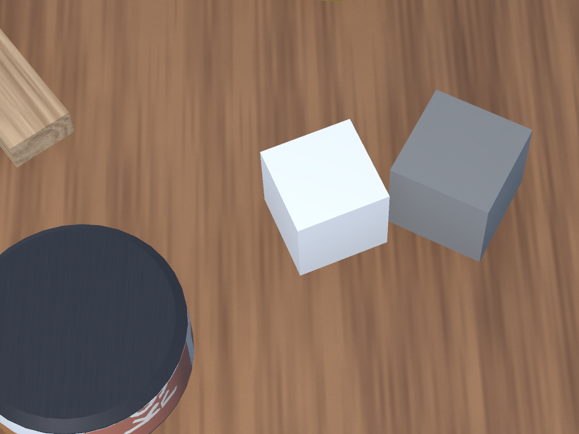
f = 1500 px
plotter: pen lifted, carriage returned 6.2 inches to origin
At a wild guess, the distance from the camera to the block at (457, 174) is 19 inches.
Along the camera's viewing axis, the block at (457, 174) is 22.4 inches out.
